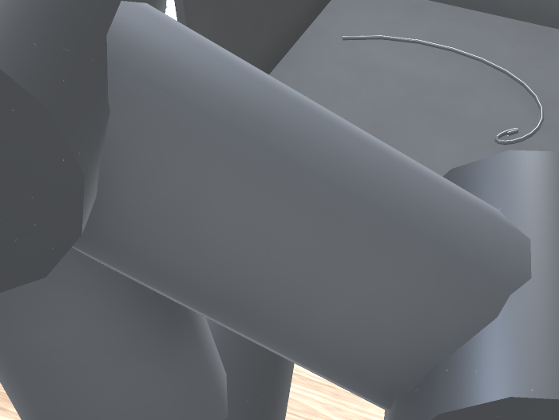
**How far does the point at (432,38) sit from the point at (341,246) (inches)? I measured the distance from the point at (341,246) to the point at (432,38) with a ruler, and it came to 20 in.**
20

